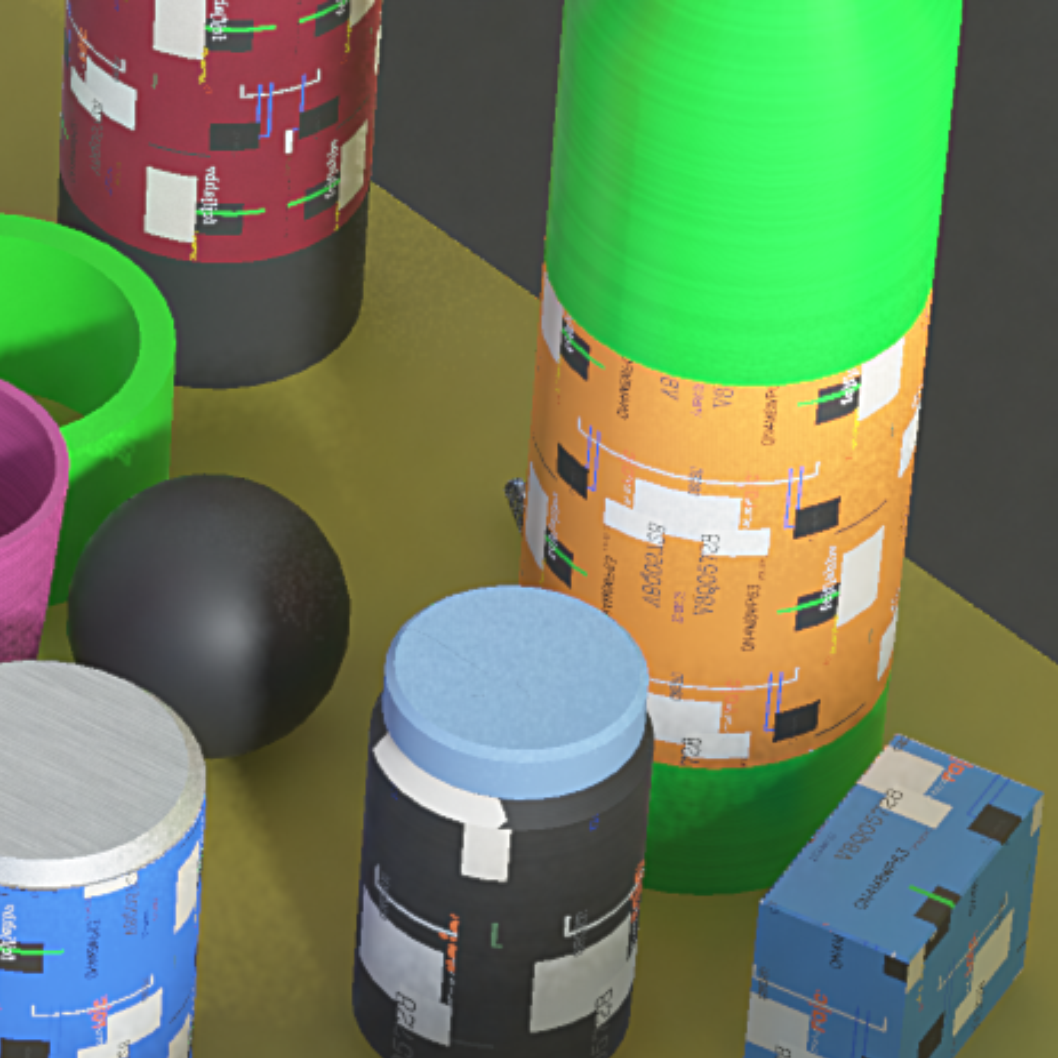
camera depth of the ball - 2.69 metres
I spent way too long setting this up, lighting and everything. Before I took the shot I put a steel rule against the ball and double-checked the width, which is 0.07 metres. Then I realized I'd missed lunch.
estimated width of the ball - 0.07 metres
